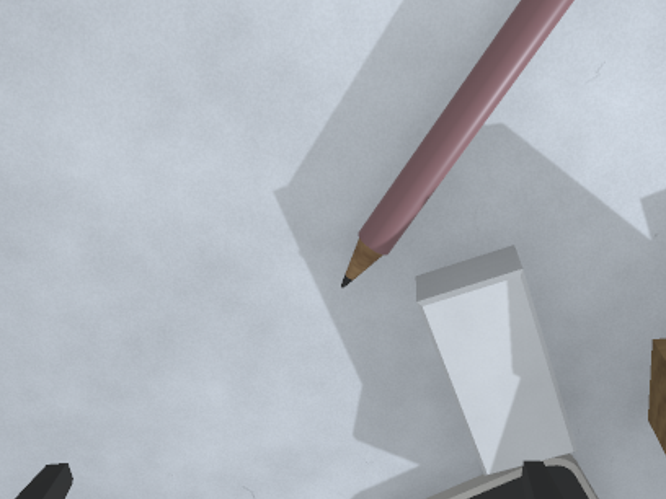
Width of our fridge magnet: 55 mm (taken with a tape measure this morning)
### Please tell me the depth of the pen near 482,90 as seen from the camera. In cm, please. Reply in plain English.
In camera coordinates, the pen near 482,90 has a depth of 17.4 cm.

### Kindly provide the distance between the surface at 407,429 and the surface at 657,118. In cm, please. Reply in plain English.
A straight line from the surface at 407,429 to the surface at 657,118 would be 12.9 cm long.

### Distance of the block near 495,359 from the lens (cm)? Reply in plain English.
In camera coordinates, the block near 495,359 has a depth of 19.5 cm.

